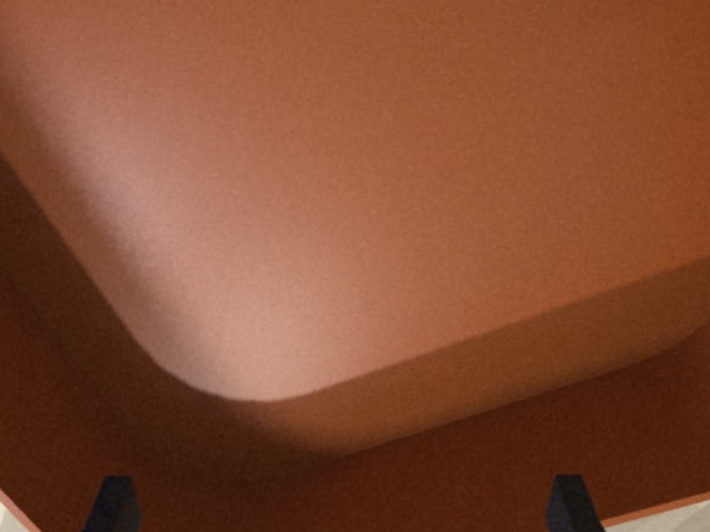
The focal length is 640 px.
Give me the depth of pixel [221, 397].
303 millimetres

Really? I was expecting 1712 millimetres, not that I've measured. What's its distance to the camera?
303 millimetres

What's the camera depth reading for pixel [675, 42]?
227 millimetres

